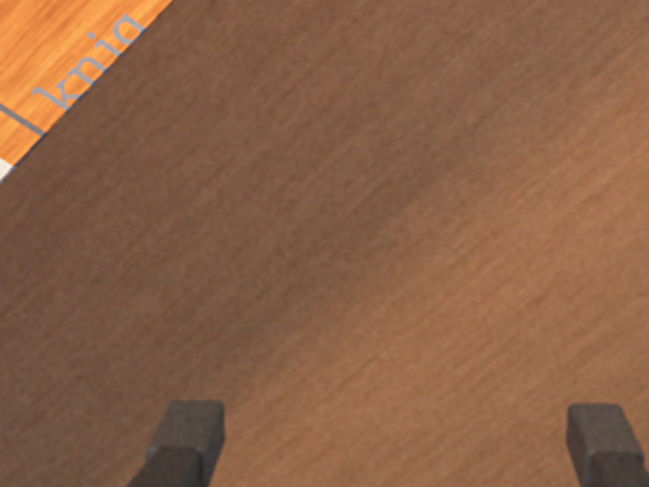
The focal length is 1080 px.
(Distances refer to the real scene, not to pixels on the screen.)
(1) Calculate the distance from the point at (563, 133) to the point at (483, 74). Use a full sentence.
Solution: Going straight from the point at (563, 133) to the point at (483, 74) covers 0.15 meters.
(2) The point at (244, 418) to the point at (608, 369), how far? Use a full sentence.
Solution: The 3D distance between the point at (244, 418) and the point at (608, 369) comes to 0.57 meters.
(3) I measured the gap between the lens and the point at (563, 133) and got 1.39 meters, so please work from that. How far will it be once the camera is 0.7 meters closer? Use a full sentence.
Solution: Going by the figure you gave, it's 0.69 meters.
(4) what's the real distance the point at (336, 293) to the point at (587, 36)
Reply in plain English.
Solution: Straight-line distance, the point at (336, 293) to the point at (587, 36): 0.49 meters.
